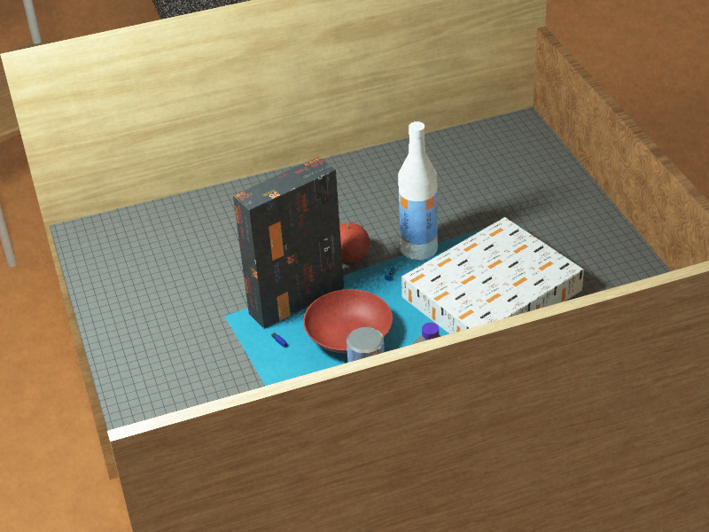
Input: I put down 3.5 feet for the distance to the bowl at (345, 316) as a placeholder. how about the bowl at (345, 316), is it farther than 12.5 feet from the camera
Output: no
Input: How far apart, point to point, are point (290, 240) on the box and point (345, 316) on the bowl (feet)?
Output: 0.7 feet
